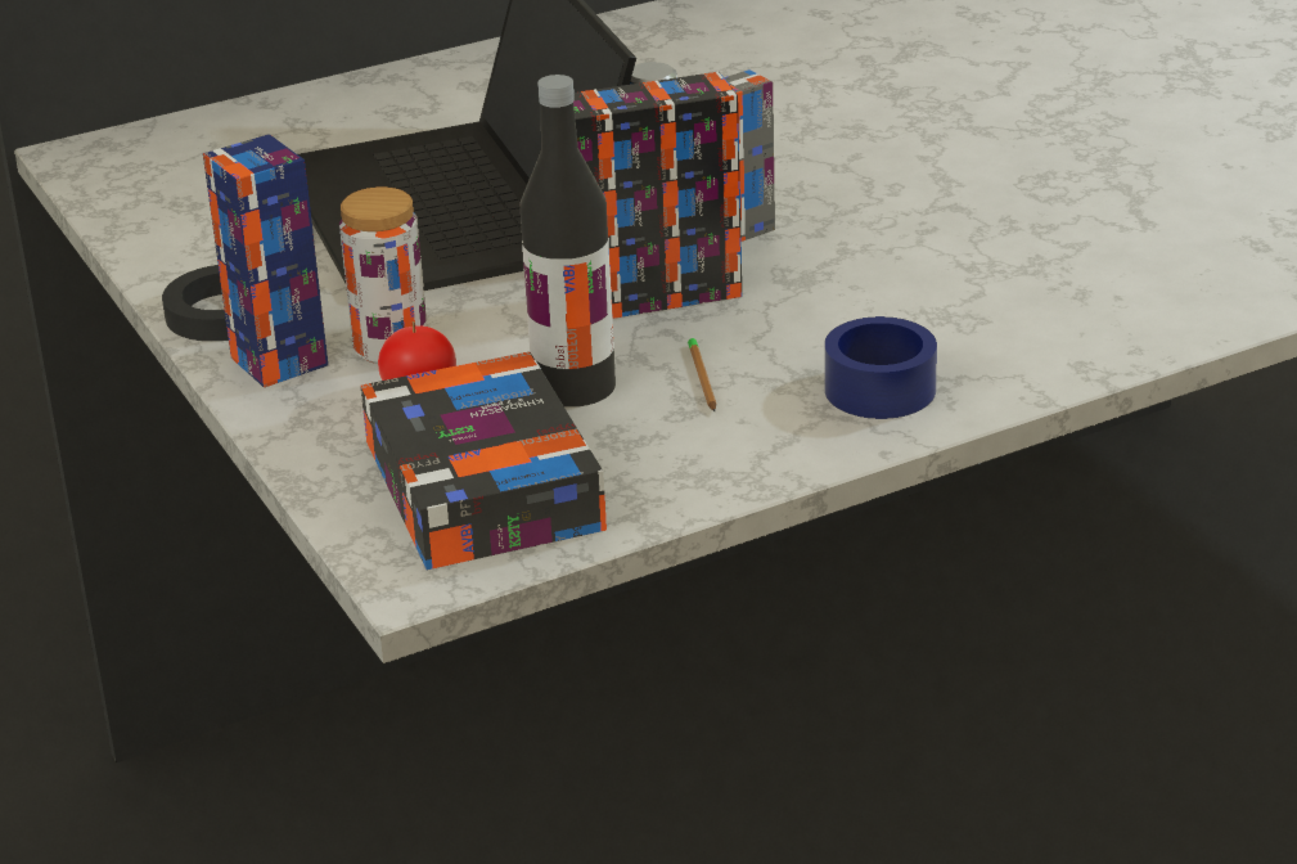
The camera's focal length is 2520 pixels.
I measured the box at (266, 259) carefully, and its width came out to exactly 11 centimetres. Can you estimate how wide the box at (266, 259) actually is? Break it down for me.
Real span ≈ 11.0 cm, as given
No estimate is needed, so the answer is 11.0 cm.
